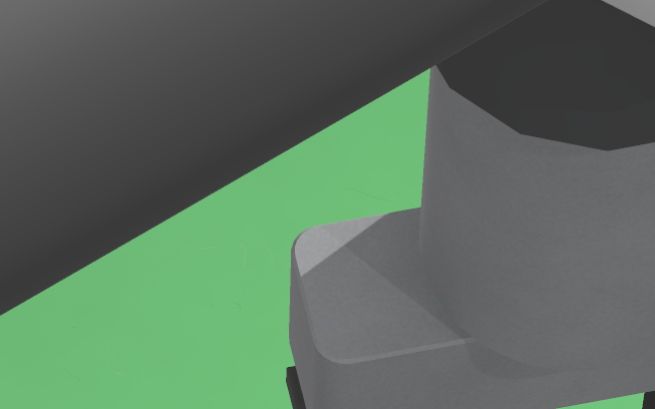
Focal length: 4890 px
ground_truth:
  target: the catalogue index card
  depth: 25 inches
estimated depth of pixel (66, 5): 23 inches
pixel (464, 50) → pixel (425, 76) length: 67 inches
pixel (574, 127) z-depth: 30 inches
